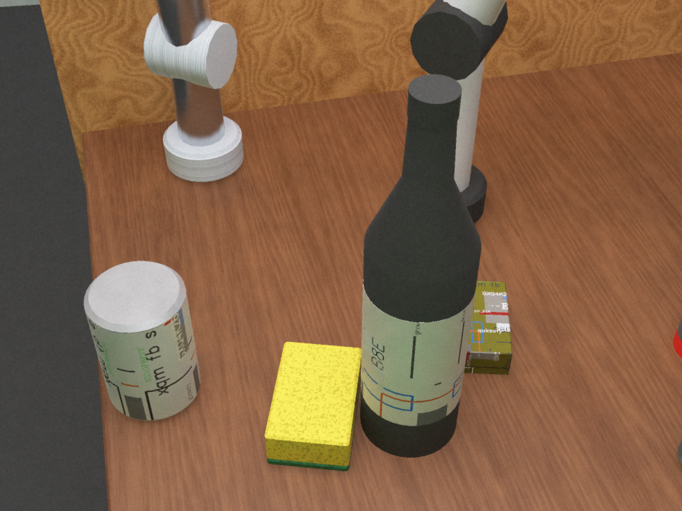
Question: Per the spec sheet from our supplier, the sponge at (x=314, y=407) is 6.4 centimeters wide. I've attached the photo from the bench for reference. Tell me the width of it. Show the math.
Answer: Physical size = 6.4 cm (given)
There's nothing to calculate: the width is 6.4 cm.
